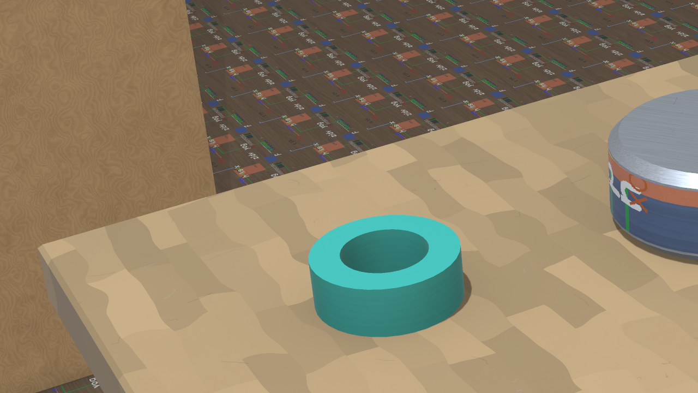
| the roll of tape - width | 2.1 in |
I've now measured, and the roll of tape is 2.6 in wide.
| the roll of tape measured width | 2.6 in |
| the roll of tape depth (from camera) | 26.3 in |
